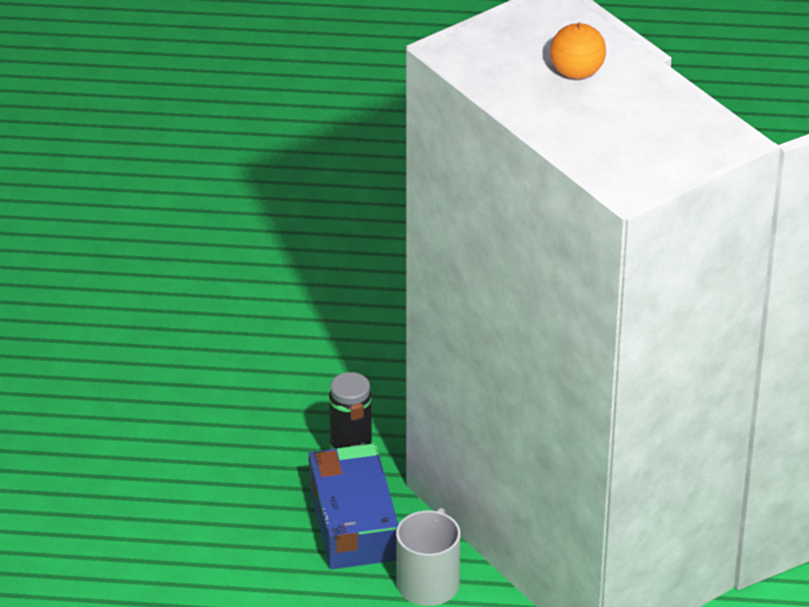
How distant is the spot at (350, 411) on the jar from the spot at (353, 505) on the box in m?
0.14 meters
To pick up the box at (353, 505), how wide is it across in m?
0.11 meters
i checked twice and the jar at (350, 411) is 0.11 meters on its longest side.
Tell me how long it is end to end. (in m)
0.11 meters
